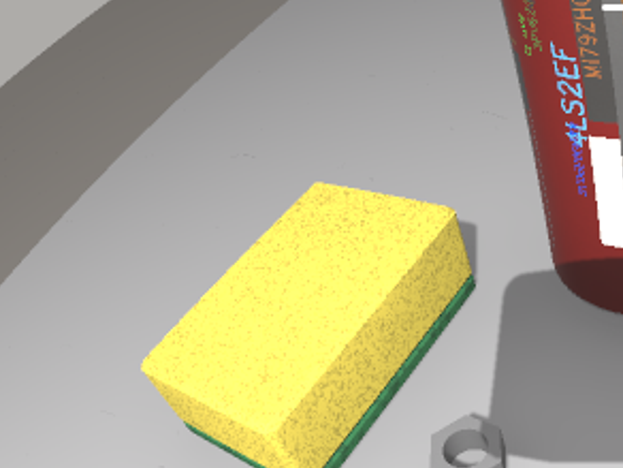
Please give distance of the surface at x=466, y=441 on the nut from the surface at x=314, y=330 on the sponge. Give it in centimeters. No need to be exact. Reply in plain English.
About 5 cm apart.

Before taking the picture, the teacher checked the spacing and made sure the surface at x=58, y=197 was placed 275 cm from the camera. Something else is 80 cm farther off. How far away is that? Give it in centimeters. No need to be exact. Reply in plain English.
Going by the figure you gave, it's 355 cm.

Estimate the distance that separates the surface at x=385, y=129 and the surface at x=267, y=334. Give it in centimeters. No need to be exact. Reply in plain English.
17 cm

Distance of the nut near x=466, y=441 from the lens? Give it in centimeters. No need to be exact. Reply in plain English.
19 cm.

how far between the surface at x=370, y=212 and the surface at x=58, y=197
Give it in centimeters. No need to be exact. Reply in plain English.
It comes to 272 cm.

